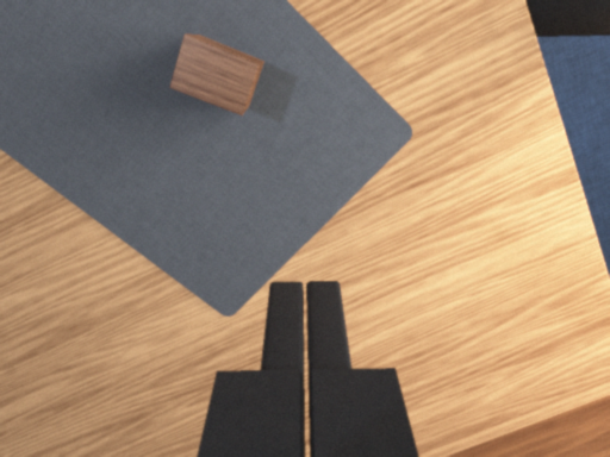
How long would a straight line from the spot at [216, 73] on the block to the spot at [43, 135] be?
roughly 212 millimeters
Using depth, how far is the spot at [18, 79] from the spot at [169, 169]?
roughly 165 millimeters
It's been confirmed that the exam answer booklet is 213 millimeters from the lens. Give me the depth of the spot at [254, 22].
roughly 451 millimeters
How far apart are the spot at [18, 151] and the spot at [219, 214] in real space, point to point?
roughly 214 millimeters
